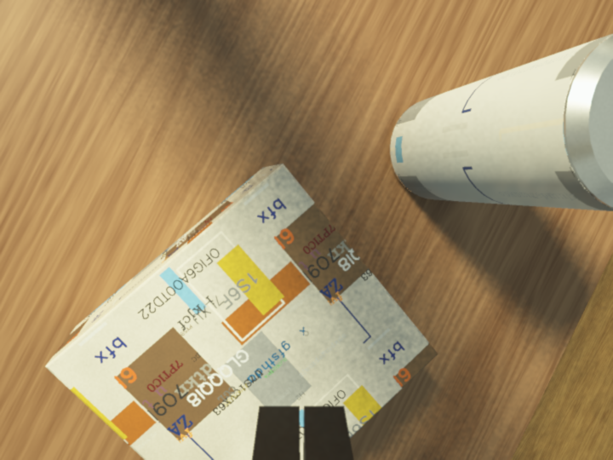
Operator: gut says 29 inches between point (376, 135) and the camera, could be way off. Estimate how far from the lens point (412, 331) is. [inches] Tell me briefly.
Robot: The depth of point (412, 331) is 8.6 inches.
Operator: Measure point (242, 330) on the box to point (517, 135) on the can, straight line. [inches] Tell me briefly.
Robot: Going straight from point (242, 330) on the box to point (517, 135) on the can covers 4.8 inches.
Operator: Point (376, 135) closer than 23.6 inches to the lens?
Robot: Yes.
